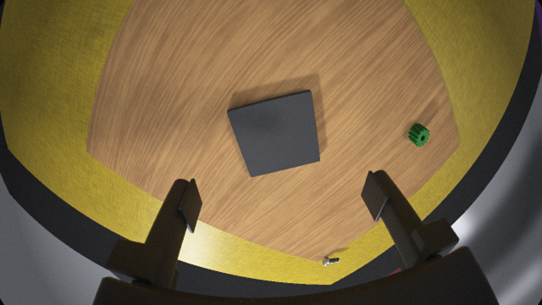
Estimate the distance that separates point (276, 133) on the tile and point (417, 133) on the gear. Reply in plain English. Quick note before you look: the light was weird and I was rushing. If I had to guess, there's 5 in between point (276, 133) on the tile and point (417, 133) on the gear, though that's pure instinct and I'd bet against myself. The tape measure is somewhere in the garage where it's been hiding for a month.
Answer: Estimated: 6.5 in.
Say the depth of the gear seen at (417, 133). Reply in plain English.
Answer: 6.9 in from the camera.
